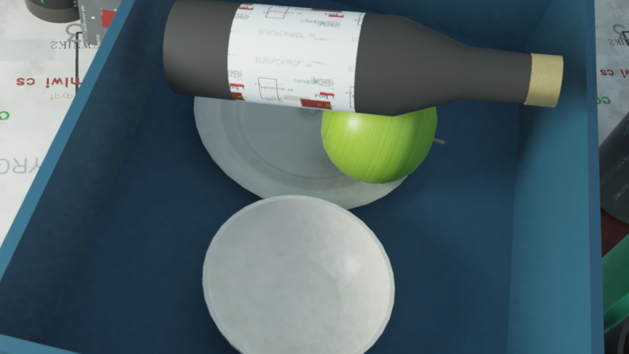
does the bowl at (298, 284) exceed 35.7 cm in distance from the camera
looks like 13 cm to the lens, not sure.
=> Yep.
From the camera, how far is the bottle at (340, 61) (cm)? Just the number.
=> 42.4
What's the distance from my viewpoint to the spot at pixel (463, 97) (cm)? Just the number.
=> 43.7
